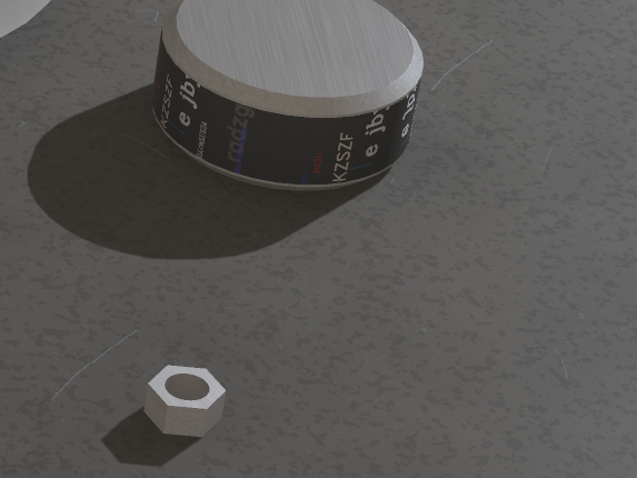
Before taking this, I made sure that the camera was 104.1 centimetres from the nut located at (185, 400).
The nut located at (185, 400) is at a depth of 104.1 centimetres.
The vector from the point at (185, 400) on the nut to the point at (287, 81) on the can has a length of 15.7 centimetres.
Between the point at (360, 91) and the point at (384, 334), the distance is 9.6 centimetres.
